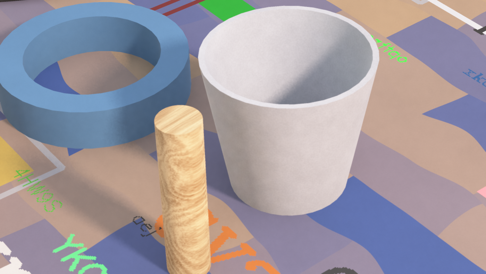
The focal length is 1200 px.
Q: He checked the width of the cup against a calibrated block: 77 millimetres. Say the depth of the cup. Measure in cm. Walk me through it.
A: Physical size ≈ 7.7 cm (from the question)
Opposite edges: (204, 86), (360, 128)
Apparent size = sqrt((360 - 204)^2 + (128 - 86)^2) = 162 px
Depth = focal length * physical size / apparent size = 1200 * 7.7 / 162 = 57.0 cm
